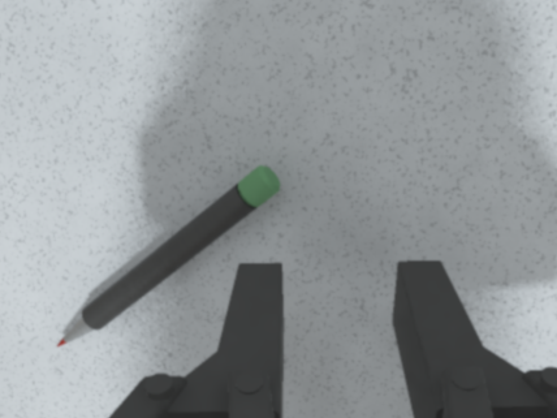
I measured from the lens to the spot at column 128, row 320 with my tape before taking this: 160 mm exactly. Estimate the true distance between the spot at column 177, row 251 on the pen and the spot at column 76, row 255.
about 35 mm
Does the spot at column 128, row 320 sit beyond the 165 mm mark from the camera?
no
